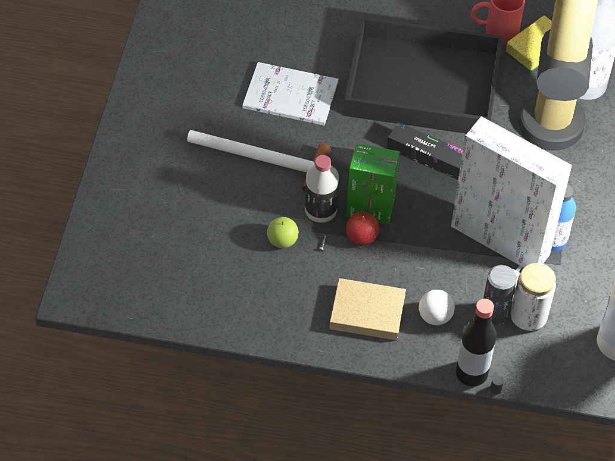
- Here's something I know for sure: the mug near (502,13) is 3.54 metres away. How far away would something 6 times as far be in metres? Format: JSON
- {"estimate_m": 21.24}
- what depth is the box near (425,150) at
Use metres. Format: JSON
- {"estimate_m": 3.4}
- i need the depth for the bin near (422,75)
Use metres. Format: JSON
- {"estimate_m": 3.56}
